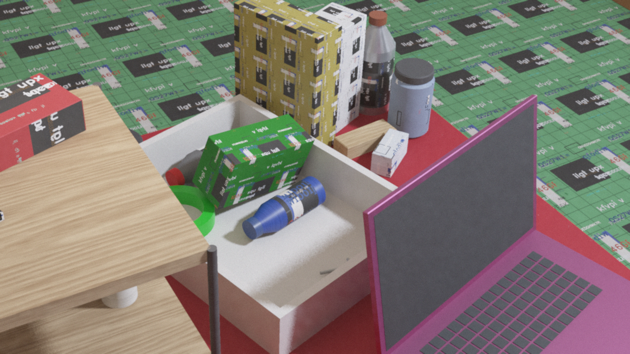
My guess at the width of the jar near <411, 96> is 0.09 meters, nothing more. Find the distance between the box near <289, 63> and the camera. 1.44 meters.
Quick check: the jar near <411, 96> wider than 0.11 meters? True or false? False.
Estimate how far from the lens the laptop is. 1.29 meters.
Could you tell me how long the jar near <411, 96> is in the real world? 0.12 meters.
